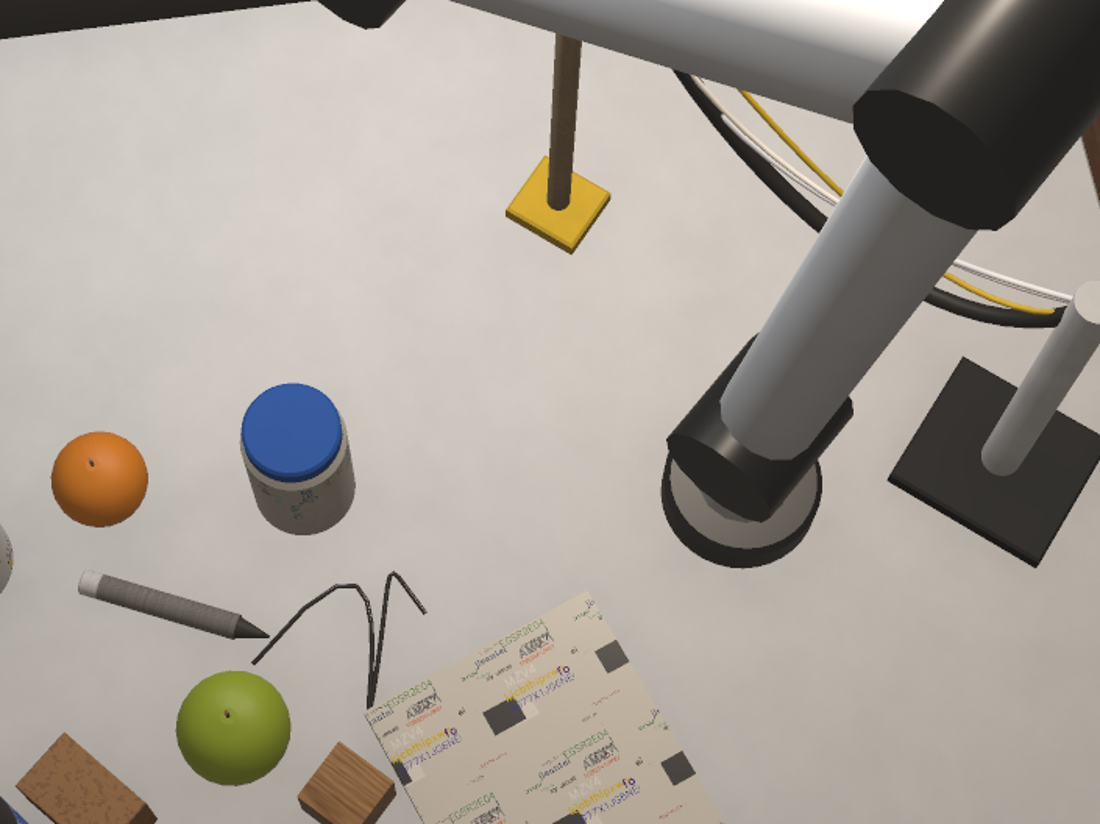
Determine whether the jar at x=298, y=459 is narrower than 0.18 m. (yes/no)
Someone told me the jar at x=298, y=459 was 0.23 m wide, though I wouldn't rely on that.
Yes
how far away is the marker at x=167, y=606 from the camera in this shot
1.45 m
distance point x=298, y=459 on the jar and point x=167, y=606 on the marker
0.15 m
